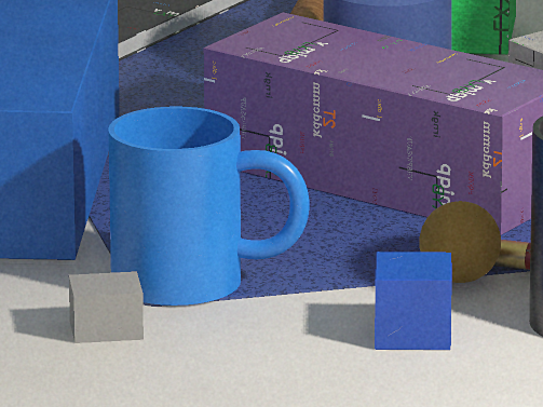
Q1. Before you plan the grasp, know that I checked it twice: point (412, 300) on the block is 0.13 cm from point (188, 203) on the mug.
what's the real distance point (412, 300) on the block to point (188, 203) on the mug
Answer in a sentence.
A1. Roughly 0.13m. The 0.13 cm figure must have the wrong number or unit.

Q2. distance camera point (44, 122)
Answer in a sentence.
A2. It's roughly 2.41m from the lens.

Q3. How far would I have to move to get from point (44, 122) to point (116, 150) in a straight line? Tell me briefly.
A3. 0.06m

